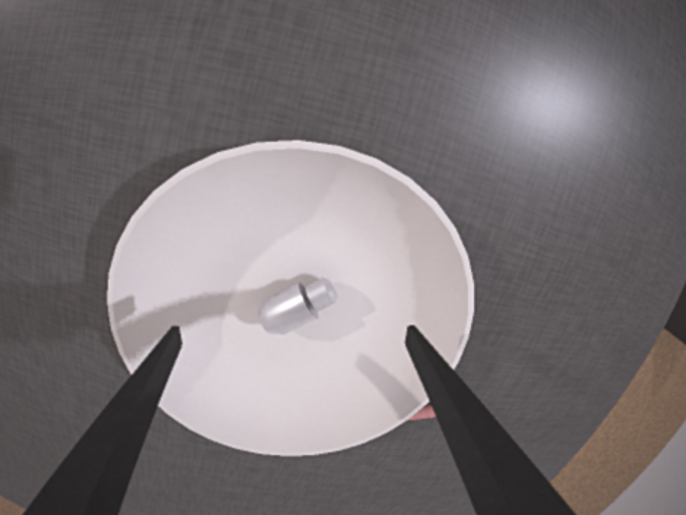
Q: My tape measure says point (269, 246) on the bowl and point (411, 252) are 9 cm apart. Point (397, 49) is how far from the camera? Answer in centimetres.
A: 19 cm.
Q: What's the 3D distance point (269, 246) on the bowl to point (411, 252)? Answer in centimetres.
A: 9 cm
